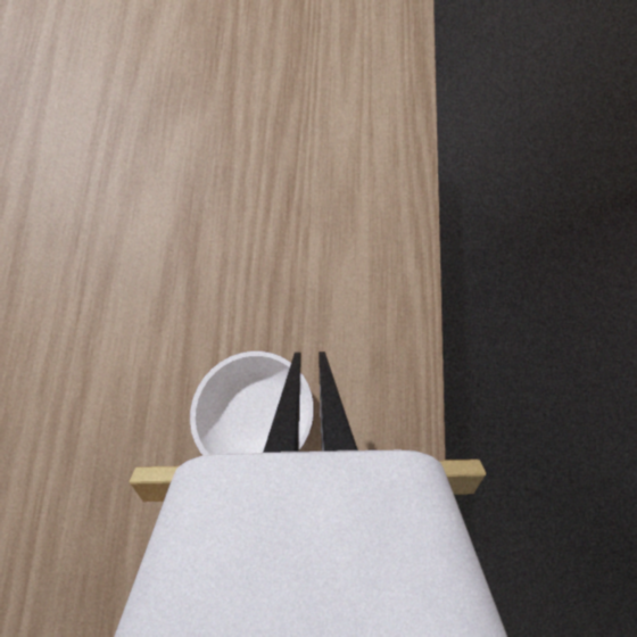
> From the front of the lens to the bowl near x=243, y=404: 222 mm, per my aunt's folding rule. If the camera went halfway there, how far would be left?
111 mm
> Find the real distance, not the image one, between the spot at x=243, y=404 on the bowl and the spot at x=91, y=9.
Roughly 341 mm
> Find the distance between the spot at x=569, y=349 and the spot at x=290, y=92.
Roughly 1364 mm
